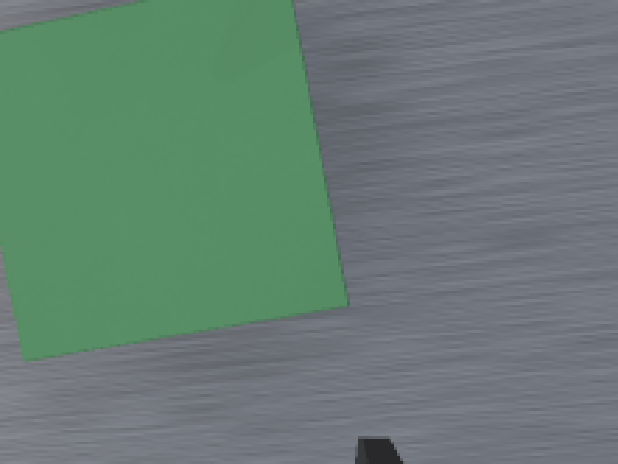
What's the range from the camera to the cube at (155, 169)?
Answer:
about 174 mm
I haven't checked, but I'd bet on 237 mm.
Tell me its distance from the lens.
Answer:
about 174 mm
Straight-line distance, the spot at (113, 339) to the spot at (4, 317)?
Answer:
about 66 mm
